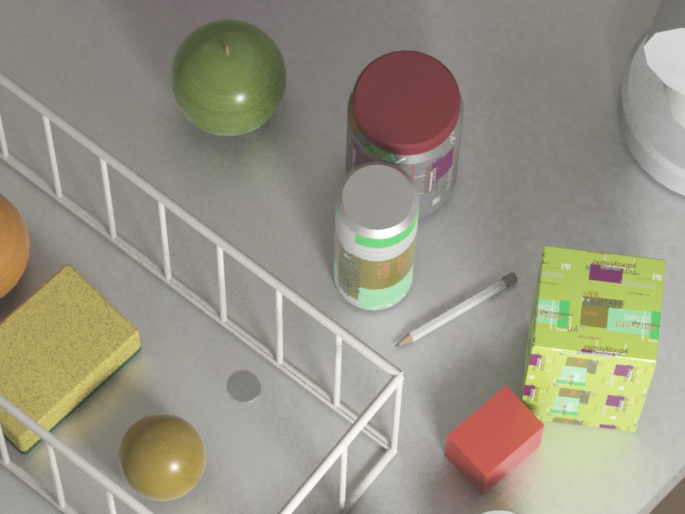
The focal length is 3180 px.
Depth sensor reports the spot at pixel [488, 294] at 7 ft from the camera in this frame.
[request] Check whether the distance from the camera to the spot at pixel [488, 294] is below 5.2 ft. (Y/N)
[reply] N
